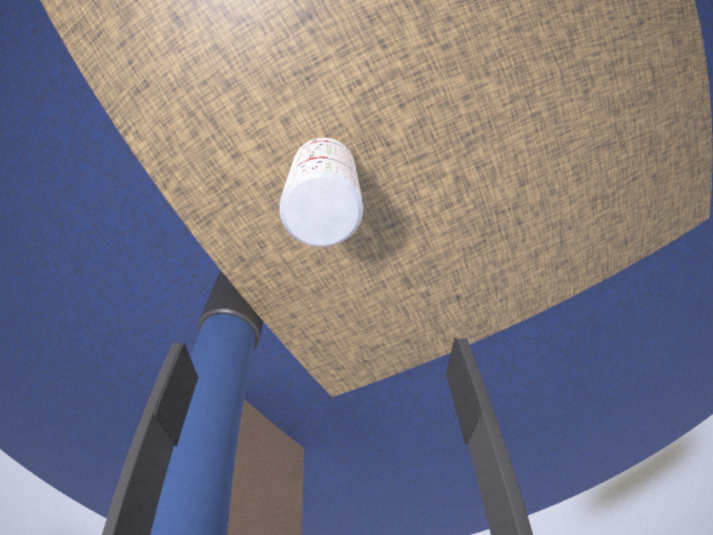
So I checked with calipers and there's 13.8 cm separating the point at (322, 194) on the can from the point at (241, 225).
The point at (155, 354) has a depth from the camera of 112.7 cm.
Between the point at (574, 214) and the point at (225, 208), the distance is 34.2 cm.
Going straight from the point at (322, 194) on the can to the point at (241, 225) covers 13.8 cm.
